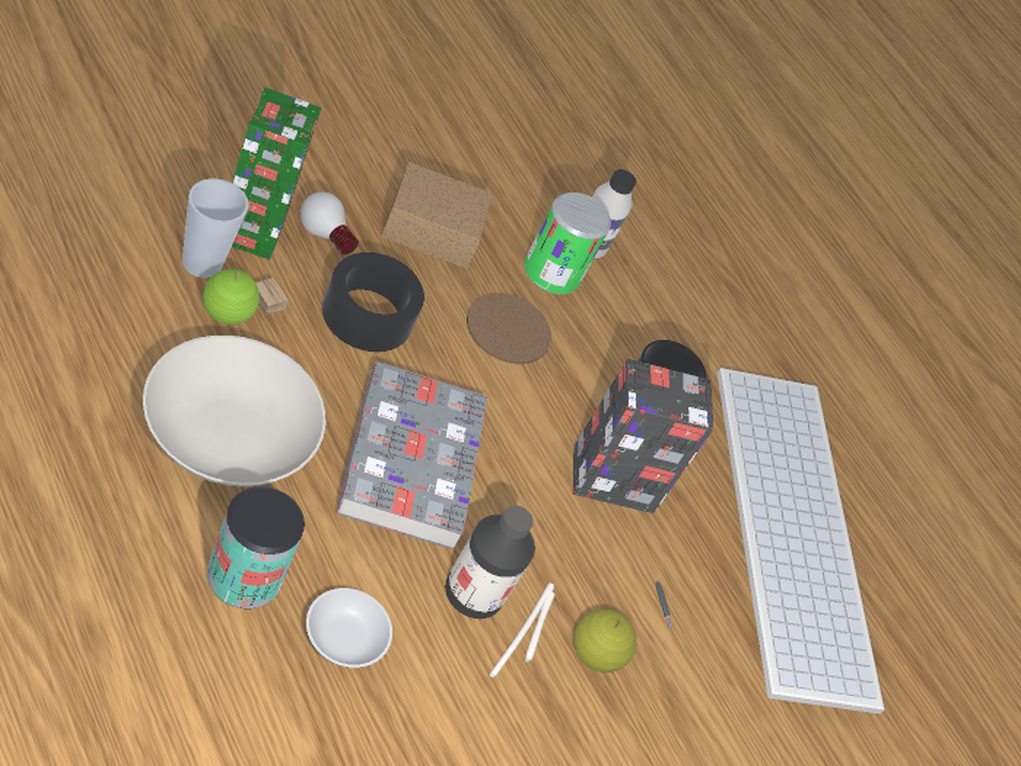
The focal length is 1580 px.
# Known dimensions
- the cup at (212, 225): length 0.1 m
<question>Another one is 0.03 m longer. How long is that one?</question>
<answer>0.13 m.</answer>
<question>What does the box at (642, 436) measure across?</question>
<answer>0.1 m.</answer>
